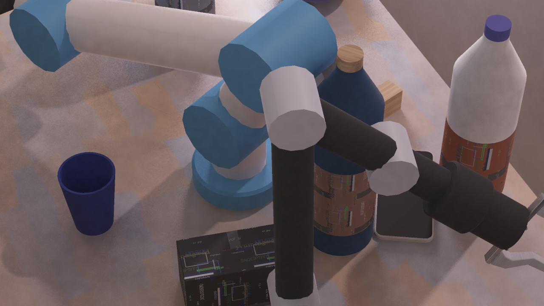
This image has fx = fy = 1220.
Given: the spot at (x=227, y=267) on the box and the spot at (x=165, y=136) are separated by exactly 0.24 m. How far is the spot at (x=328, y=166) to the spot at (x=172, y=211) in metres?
0.2

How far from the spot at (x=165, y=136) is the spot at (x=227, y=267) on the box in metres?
0.24

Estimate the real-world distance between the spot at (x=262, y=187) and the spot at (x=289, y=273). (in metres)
0.22

